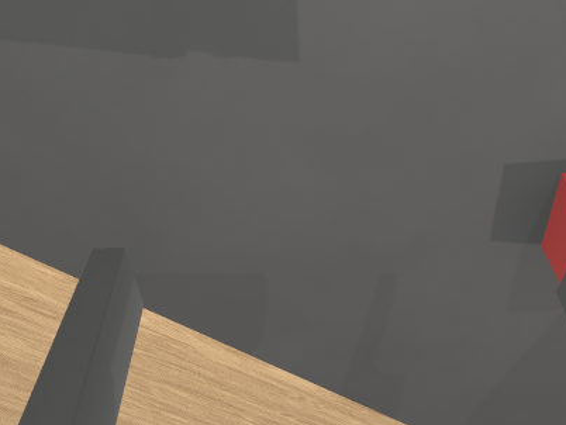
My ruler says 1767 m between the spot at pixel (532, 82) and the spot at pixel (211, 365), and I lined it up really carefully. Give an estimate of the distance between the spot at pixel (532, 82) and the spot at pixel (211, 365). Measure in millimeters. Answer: About 1767 mm, going by the photo. Is 1767 m a typo?
